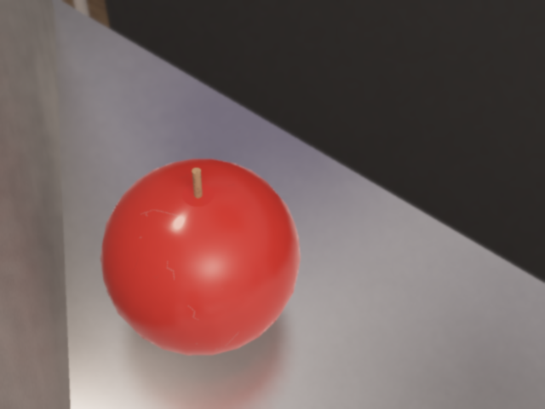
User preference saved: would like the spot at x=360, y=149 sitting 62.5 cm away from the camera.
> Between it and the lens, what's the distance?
70.8 cm
